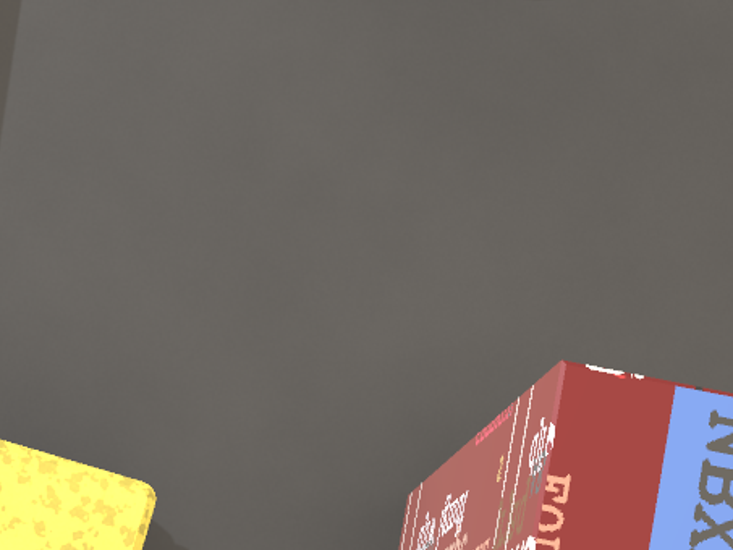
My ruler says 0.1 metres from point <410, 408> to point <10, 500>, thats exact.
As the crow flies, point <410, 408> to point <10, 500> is 0.1 metres.
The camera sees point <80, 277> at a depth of 0.96 metres.
